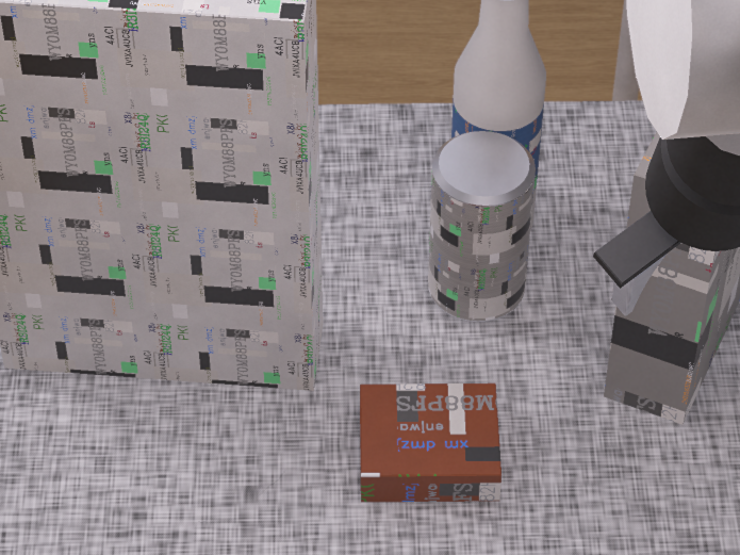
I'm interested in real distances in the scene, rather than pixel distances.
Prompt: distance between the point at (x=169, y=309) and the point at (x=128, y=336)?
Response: 0.04 metres

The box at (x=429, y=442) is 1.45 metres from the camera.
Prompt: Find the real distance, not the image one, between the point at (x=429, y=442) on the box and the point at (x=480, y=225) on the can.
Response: 0.15 metres

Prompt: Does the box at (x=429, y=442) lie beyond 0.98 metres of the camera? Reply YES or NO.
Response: YES

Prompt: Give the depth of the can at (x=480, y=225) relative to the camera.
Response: 1.48 metres

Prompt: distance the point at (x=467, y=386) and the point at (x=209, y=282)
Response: 0.19 metres

